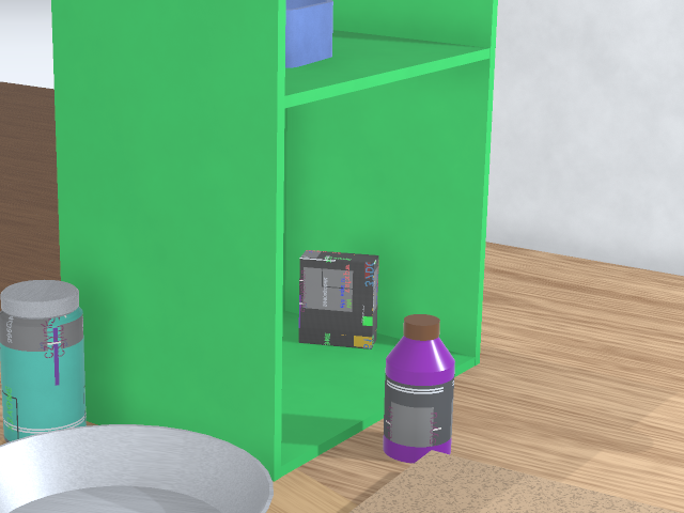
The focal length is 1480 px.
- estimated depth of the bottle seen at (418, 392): 121.7 centimeters
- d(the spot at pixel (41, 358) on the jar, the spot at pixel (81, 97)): 21.6 centimeters
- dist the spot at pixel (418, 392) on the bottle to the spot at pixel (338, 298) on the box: 26.1 centimeters
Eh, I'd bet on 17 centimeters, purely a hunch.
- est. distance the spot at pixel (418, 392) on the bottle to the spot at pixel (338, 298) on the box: 26.1 centimeters
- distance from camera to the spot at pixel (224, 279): 117.5 centimeters
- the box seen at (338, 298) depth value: 146 centimeters
